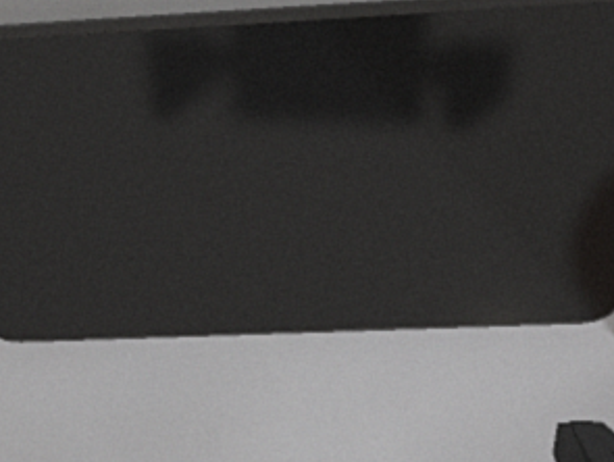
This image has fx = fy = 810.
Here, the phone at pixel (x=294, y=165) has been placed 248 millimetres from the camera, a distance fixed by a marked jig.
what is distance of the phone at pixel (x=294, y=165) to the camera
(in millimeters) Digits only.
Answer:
248
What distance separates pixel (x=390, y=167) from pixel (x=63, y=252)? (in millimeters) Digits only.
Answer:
110
